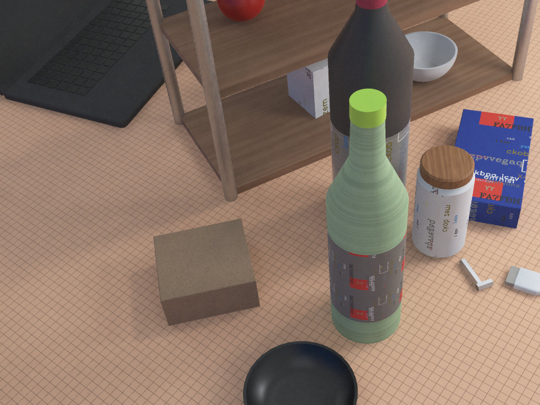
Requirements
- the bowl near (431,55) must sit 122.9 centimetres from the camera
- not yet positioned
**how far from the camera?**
Seen from the camera, the bowl near (431,55) lies at a depth of 108.1 centimetres.

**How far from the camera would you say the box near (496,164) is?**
The distance from the camera to the box near (496,164) is 89.3 centimetres.

